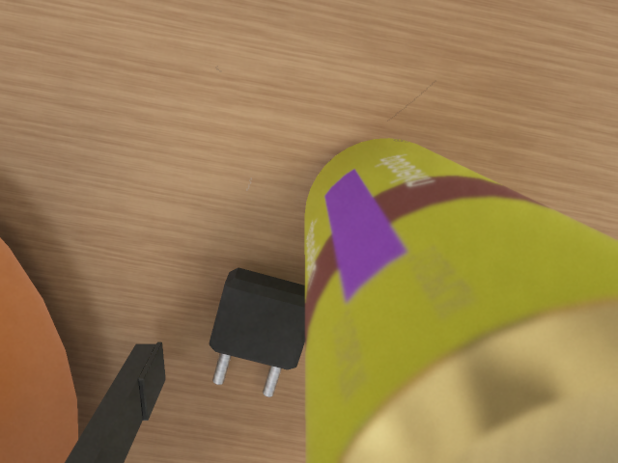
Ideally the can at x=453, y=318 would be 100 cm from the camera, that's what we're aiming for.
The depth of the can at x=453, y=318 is 4 cm.
